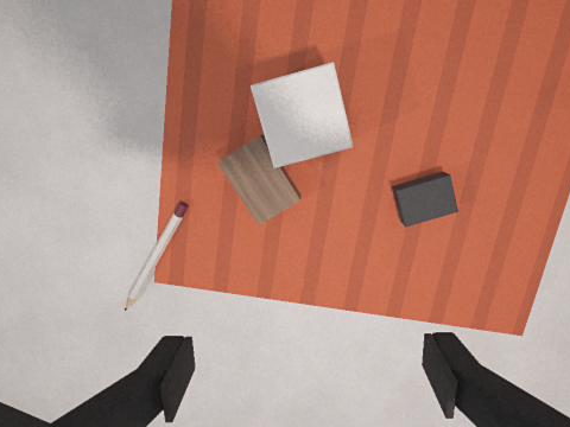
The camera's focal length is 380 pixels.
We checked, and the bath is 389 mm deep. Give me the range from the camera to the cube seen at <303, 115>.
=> 249 mm
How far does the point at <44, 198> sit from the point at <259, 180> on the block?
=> 186 mm
